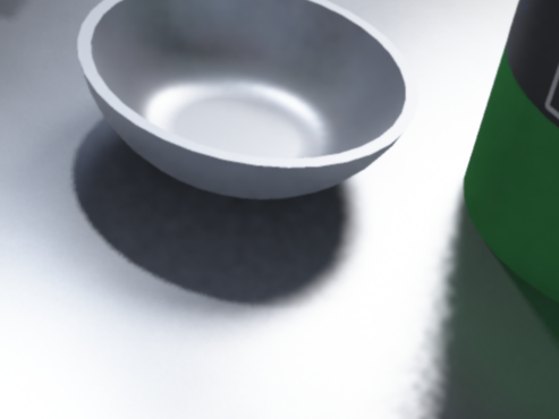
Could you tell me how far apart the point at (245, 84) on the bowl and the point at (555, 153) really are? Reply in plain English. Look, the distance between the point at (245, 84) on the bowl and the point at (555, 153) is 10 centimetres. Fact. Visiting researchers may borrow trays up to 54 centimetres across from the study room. It comes to 10 centimetres.
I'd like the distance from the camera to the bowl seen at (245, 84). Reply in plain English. 42.2 centimetres.
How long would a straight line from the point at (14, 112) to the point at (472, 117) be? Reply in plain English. It comes to 13.3 centimetres.
